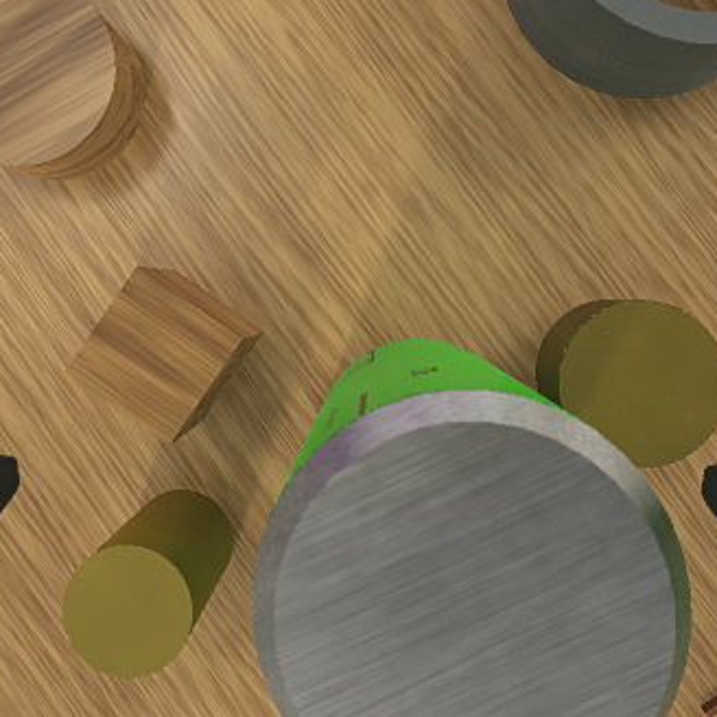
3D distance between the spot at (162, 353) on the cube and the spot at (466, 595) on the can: 11.6 cm.
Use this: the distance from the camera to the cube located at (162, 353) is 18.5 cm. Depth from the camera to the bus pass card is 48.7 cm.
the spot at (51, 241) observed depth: 21.8 cm.
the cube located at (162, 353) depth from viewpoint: 18.5 cm.
